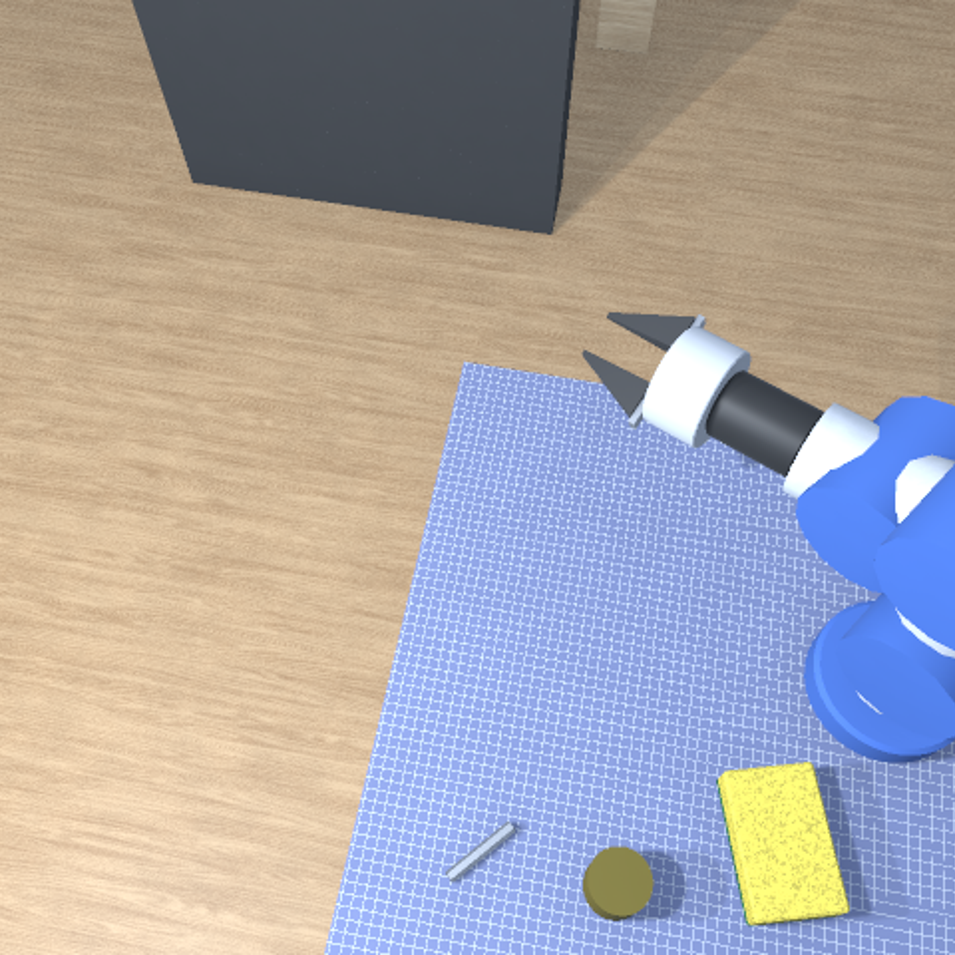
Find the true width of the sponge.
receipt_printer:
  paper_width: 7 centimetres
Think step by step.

Depth ≈ 76.9 cm
Edge pixels: (733, 853), (830, 833)
Span in the image = √((830 − 733)² + (853 − 833)²) = 99 px
Focal length ≈ 1040 px
Real span = depth × span in the image ÷ focal length = 76.9 × 99 ÷ 1040 = 7.3 cm
